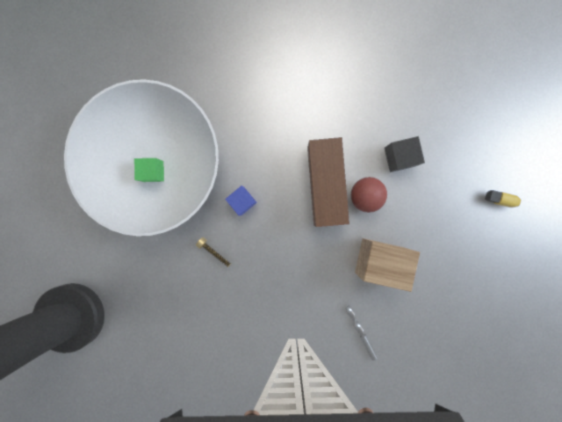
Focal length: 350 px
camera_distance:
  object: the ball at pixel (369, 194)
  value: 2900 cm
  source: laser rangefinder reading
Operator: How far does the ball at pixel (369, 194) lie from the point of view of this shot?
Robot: I think there's been a mix-up: it looks like 42.1 cm, not 2900 cm.
